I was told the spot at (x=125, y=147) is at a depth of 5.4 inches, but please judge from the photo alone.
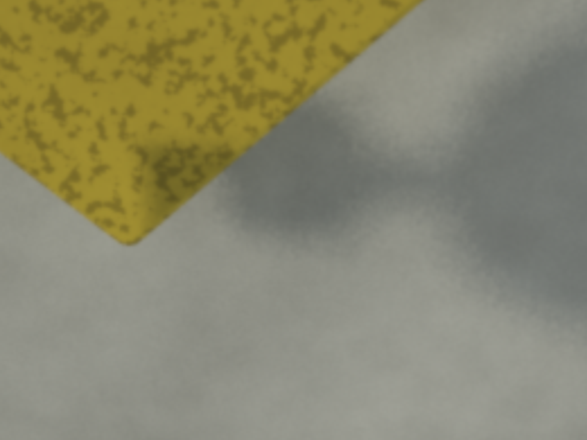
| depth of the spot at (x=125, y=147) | 7 inches |
